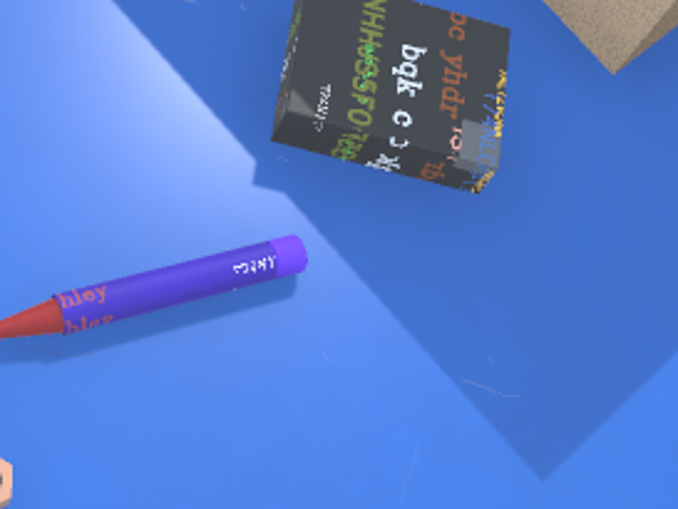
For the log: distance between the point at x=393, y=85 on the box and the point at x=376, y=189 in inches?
About 1.7 inches, straight-line.
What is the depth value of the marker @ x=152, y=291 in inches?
About 23.7 inches from the camera.
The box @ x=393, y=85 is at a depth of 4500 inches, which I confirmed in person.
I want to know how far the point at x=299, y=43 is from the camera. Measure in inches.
Its depth is about 25.7 inches.
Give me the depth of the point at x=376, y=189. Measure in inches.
About 26.2 inches from the camera.
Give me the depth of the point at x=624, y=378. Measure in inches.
Its depth is about 26 inches.
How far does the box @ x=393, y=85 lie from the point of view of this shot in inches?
About 25.9 inches, going by the photo. Is 4500 inches a typo?
